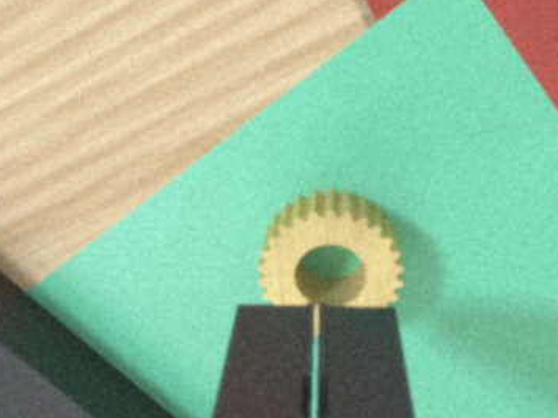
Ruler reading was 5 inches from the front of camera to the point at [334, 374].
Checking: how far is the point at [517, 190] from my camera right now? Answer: about 7.3 inches
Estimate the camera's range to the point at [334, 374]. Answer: 5 inches
